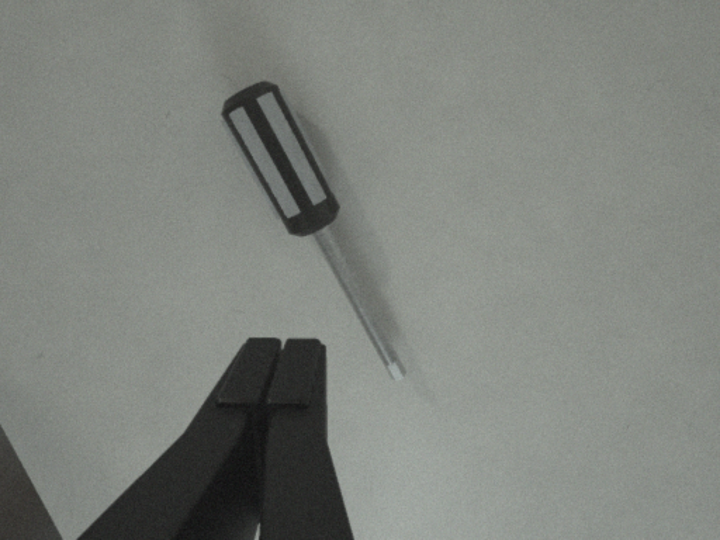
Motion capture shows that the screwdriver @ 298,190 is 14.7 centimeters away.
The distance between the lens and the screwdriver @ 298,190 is 14.7 centimeters.
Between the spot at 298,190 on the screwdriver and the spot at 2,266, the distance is 13.3 centimeters.
